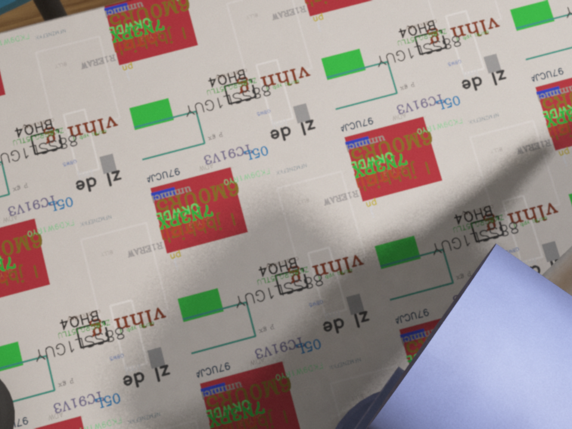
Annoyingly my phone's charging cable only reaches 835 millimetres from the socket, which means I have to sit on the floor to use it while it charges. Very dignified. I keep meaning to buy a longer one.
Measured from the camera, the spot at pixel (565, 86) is 1052 millimetres away.
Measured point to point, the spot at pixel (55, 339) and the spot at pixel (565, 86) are 453 millimetres apart.
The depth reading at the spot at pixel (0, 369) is 1013 millimetres.
